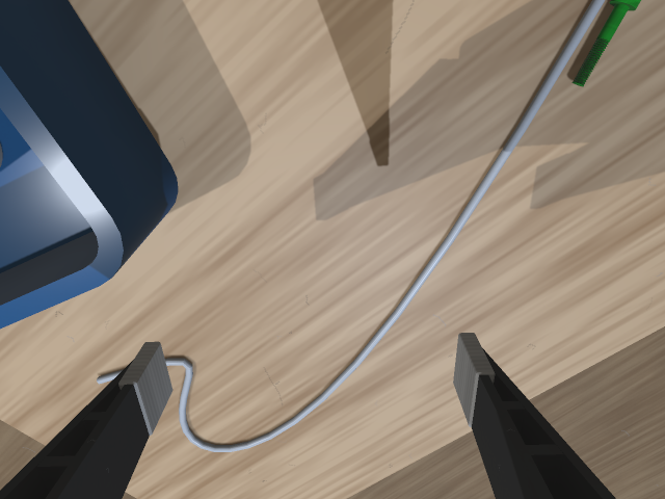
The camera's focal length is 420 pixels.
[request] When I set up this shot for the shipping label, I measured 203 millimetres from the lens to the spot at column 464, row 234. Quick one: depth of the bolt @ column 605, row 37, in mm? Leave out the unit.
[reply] 160
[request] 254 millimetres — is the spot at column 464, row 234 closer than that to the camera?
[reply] yes
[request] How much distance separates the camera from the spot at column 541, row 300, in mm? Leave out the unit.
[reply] 222
